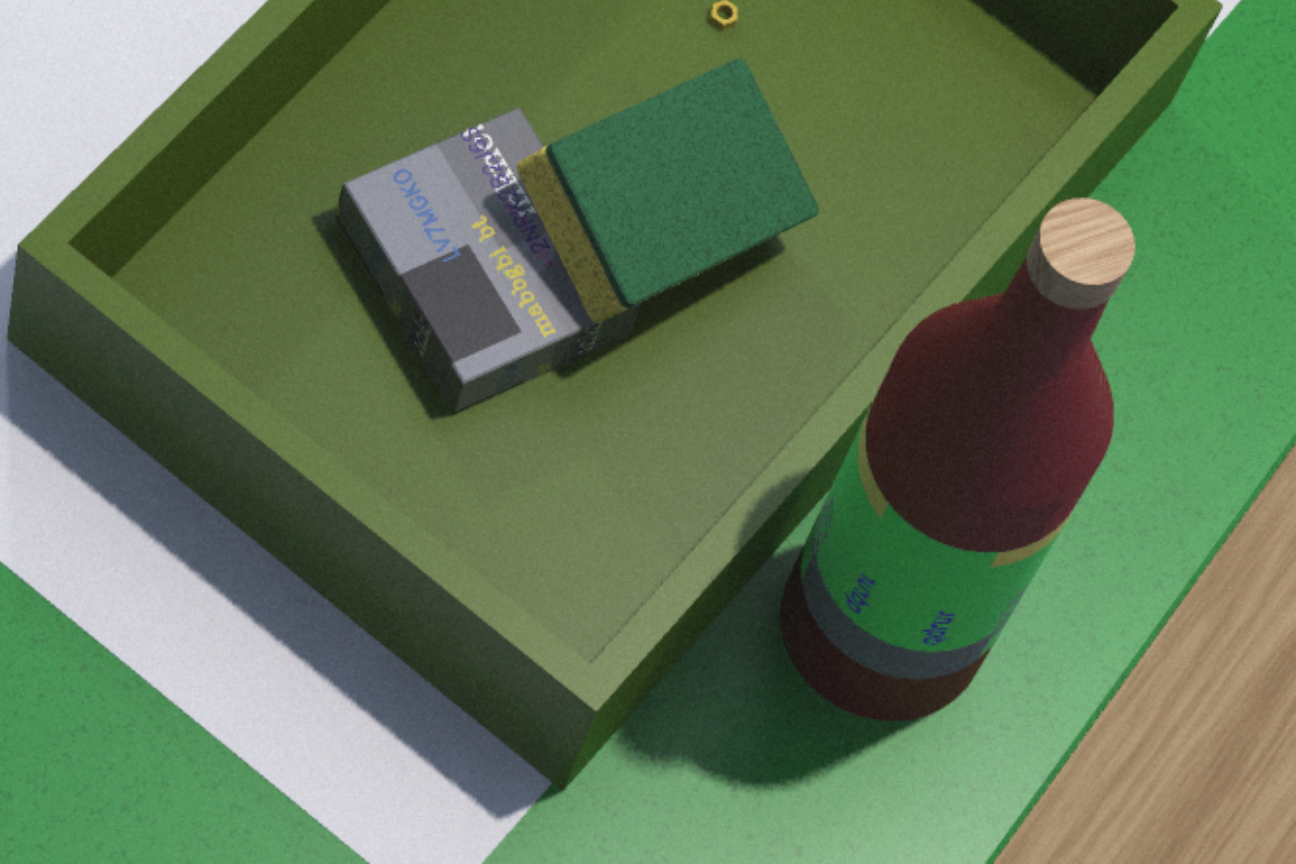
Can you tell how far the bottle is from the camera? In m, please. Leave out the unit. 1.59
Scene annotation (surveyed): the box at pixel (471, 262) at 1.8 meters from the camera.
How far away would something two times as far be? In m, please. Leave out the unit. 3.6
